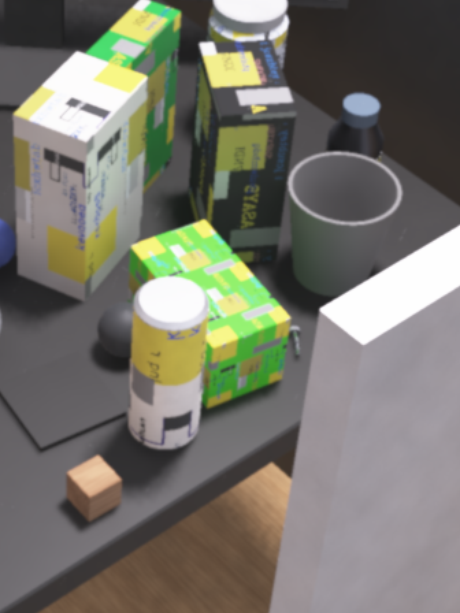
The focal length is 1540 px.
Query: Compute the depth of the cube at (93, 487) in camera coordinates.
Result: 42.5 inches
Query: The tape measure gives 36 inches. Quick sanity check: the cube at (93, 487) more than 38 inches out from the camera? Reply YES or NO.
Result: NO
